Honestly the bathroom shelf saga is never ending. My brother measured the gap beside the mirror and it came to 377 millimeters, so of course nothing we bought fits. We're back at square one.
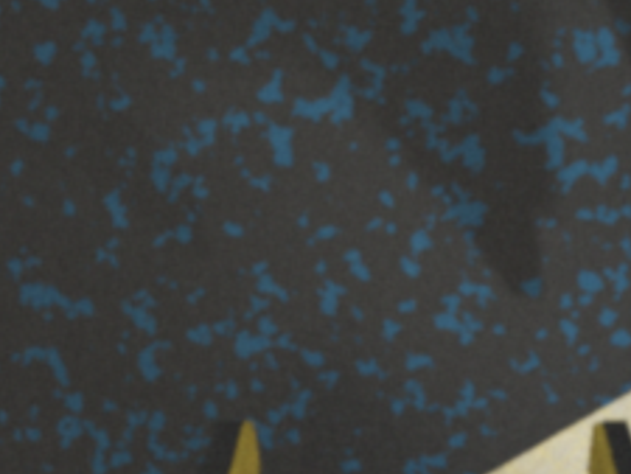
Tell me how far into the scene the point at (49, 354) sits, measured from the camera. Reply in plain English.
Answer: The point at (49, 354) has a depth from the camera of 224 millimeters.
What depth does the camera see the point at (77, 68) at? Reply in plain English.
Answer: The range from the camera to the point at (77, 68) is 209 millimeters.
